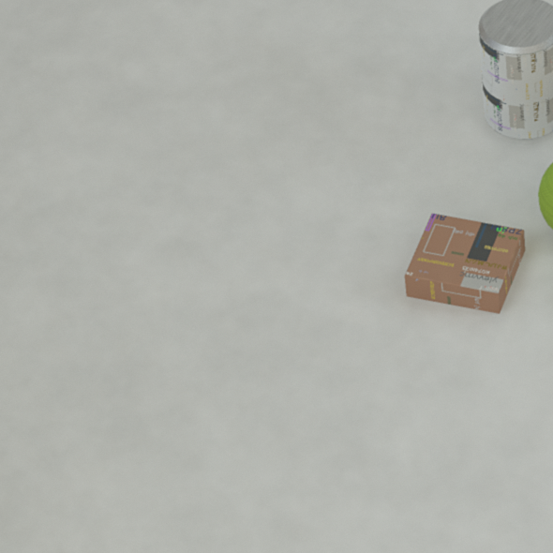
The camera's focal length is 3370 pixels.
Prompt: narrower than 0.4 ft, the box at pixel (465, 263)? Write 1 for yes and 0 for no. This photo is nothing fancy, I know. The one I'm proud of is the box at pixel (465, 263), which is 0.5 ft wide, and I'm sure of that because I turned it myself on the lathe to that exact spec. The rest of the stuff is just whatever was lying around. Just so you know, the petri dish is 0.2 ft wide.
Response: 0.

